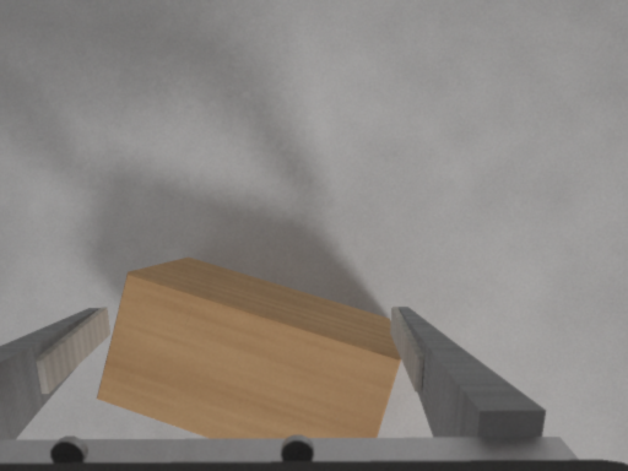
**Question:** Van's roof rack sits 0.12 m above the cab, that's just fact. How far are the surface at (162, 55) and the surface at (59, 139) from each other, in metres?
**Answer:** approx 0.062 m

